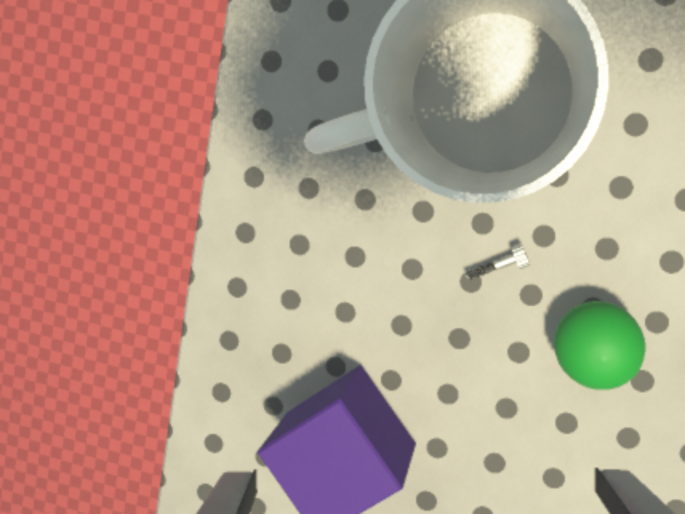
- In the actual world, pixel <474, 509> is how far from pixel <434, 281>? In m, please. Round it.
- 0.12 meters
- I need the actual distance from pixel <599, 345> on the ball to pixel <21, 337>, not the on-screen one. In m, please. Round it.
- 1.45 meters
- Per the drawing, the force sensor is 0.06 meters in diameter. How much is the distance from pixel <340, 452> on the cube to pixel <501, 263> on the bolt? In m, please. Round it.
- 0.12 meters
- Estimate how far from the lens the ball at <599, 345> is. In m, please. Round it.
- 0.31 meters
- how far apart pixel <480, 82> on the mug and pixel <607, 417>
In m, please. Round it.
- 0.17 meters
